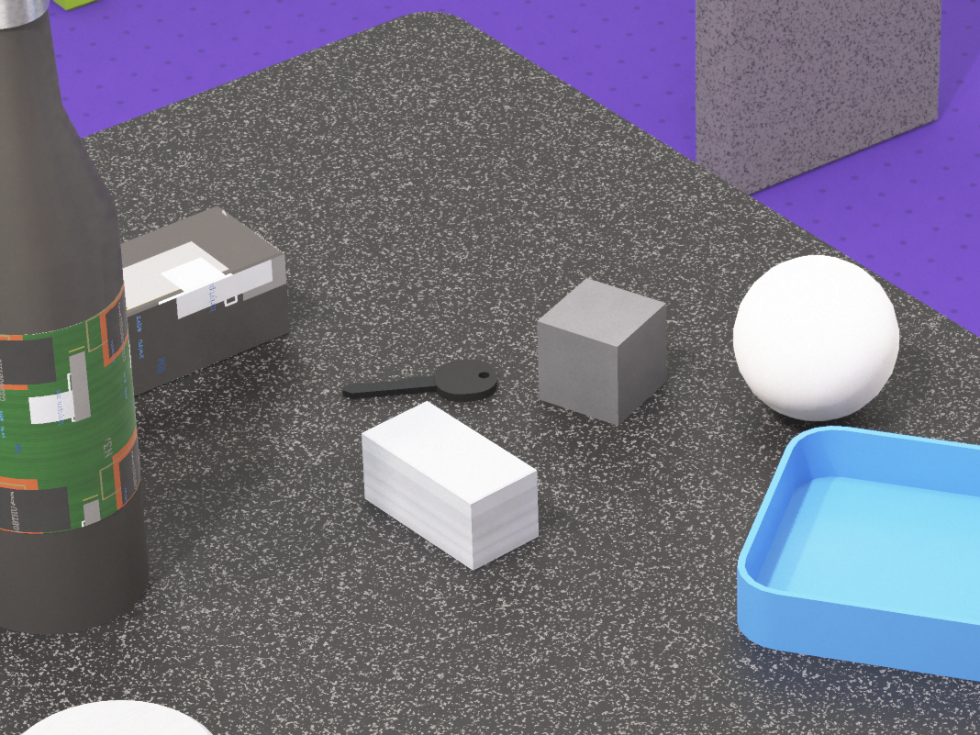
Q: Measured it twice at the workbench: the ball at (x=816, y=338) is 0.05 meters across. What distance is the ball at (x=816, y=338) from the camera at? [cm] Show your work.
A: Real size = 5.0 cm, as given
Edge pixels: (736, 358), (896, 318)
Size in the image = √((896 - 736)² + (358 - 318)²) = 165 px
Focal length ≈ 4400 px
Depth = focal length · real size / size in the image = 4400 · 5.0 / 165 = 133.3 cm
